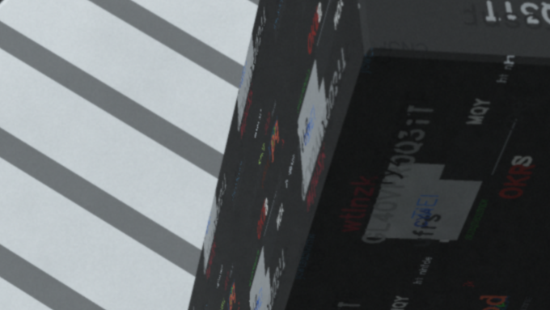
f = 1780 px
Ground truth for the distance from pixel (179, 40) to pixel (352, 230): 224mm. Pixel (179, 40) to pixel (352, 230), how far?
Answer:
224mm
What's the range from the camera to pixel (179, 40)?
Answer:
503mm
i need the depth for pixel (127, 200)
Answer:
468mm
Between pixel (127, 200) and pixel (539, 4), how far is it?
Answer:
224mm
